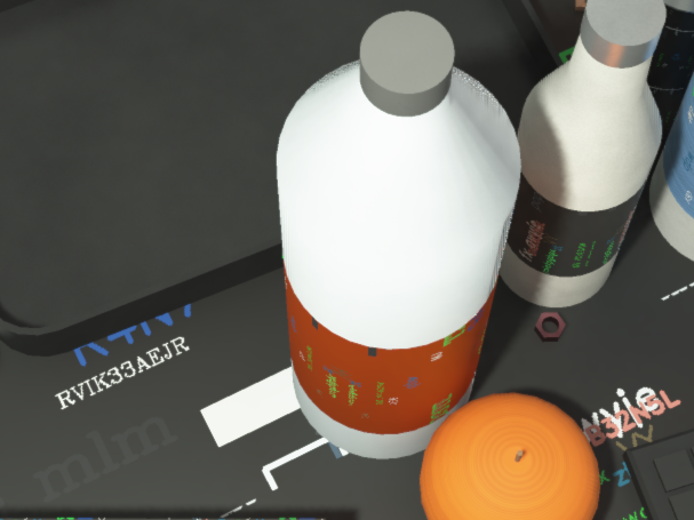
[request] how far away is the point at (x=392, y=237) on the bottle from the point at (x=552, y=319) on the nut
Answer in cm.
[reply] Around 26.5 cm, point to point.
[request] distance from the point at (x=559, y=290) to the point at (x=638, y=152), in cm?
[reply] Looks like 13 cm.
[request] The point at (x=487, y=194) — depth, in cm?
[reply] 58.6 cm or so.
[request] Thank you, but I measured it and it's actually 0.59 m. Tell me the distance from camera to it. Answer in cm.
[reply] According to the information above, 59 cm.
